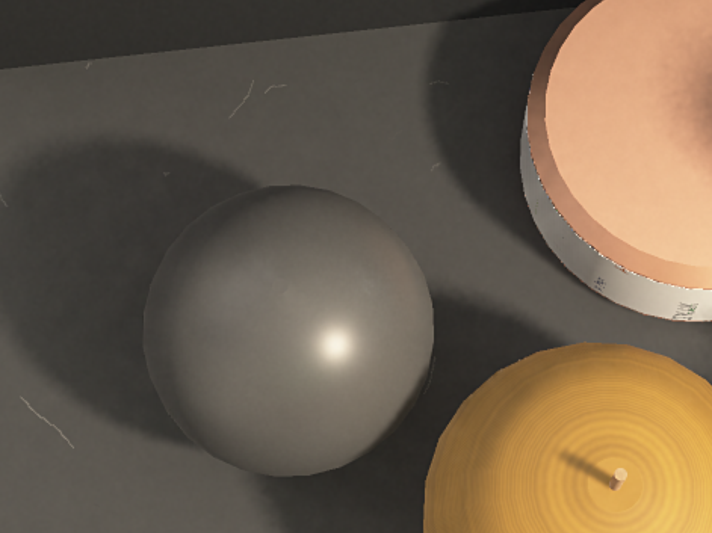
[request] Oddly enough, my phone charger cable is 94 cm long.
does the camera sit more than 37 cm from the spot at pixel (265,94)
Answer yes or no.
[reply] yes
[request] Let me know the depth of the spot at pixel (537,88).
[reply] Somewhere near 43 cm.
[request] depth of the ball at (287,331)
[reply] Somewhere near 38 cm.
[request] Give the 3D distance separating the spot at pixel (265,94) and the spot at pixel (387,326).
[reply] The distance is about 10 cm.
